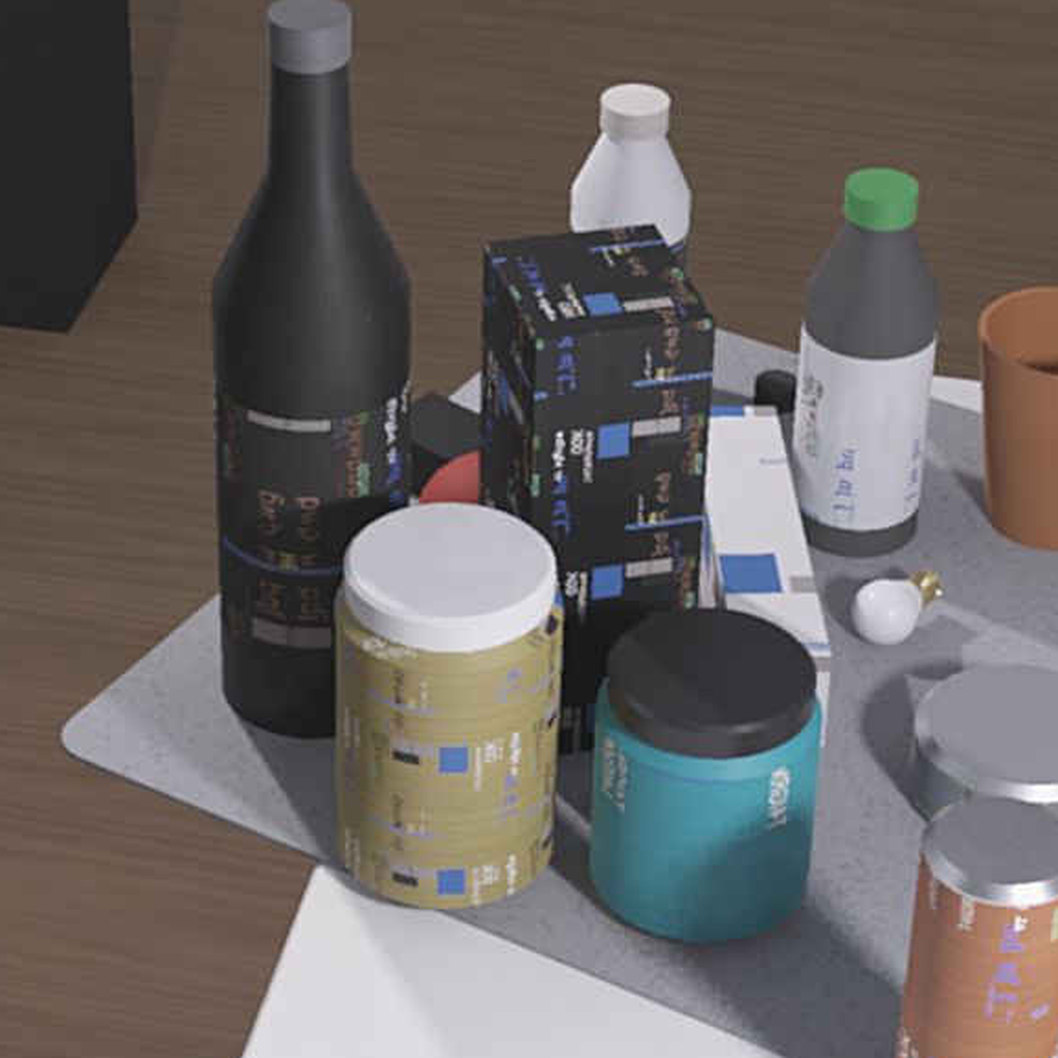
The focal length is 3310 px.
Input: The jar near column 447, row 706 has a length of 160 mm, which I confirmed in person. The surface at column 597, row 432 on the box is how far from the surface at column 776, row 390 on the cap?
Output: It comes to 328 mm.
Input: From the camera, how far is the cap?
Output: The depth is 1639 mm.
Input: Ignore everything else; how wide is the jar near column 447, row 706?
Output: 86 mm
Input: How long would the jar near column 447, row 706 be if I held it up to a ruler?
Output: It's 160 mm long.
